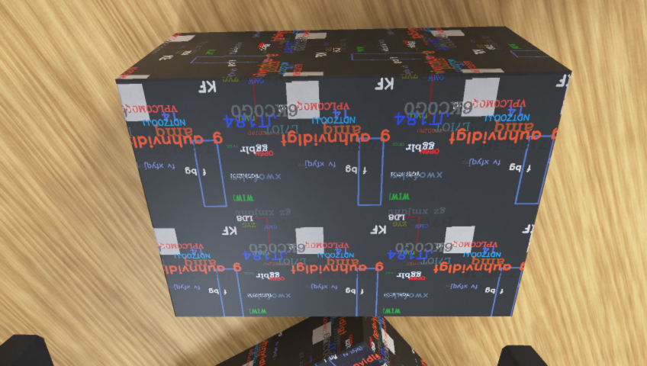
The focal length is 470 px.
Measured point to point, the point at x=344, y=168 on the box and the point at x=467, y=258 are 59 mm apart.
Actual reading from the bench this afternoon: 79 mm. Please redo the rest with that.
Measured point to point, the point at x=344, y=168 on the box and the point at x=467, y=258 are 79 mm apart.
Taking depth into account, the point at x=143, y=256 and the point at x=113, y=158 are 82 mm apart.
